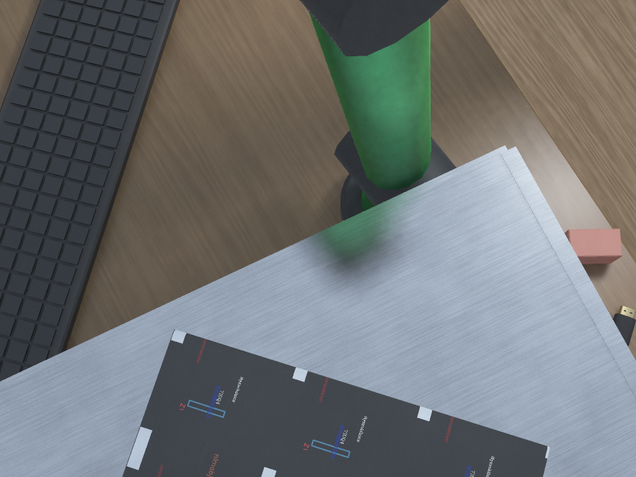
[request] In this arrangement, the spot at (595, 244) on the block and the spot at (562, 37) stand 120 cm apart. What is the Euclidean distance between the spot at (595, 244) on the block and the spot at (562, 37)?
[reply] 120 cm
